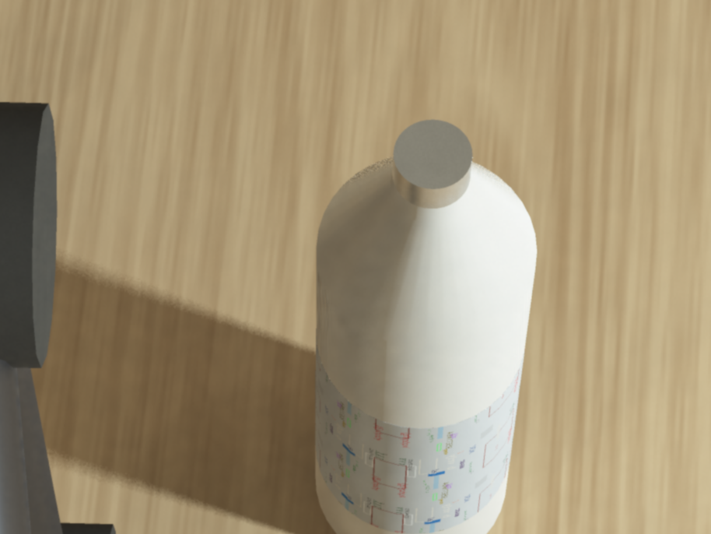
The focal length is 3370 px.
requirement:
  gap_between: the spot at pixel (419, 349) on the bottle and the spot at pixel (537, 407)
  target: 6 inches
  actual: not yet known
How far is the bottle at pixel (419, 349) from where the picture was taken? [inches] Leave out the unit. 52.3
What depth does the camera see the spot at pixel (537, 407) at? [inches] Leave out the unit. 61.8
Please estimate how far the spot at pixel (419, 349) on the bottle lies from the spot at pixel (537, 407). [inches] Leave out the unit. 9.9
